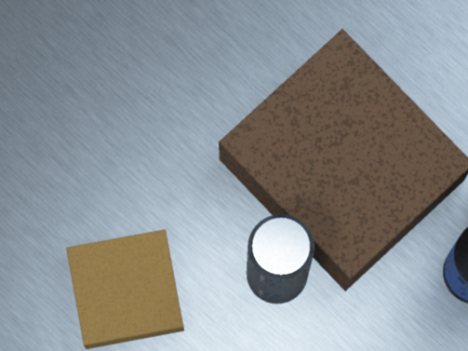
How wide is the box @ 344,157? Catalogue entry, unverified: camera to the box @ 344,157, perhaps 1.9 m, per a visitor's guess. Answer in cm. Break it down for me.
Depth: about 154.5 cm
Opposite edges: (276, 88), (411, 229)
Span in the image = sqrt((411 - 276)^2 + (229 - 88)^2) = 195 px
Focal length: about 1850 px
Real span = depth * span in the image / focal length = 154.5 * 195 / 1850 = 16.3 cm
